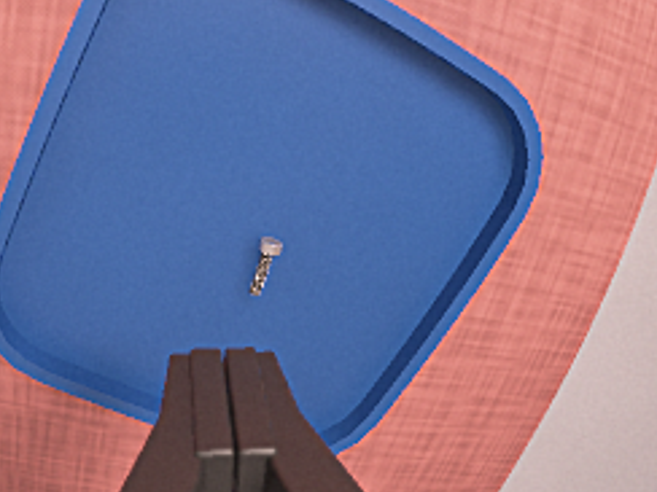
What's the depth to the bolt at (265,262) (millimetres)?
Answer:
approximately 251 mm
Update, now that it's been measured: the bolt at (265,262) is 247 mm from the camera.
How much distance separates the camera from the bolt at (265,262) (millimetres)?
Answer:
247 mm
